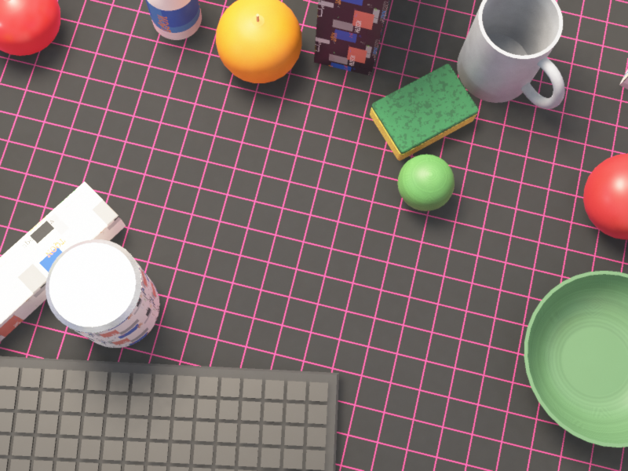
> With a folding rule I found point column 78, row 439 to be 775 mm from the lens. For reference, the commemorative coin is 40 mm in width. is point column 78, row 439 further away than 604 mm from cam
yes
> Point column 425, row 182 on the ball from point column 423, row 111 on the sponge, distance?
approximately 84 mm
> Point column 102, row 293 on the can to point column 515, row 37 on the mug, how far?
approximately 487 mm
